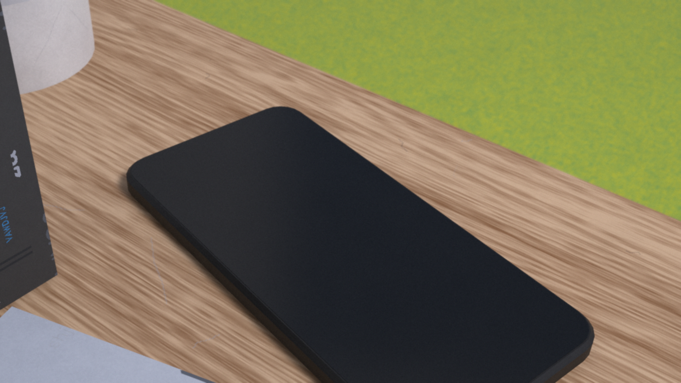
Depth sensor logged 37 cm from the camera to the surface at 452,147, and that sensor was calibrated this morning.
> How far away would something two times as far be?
74 cm
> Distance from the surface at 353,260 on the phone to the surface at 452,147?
Approx. 9.2 cm
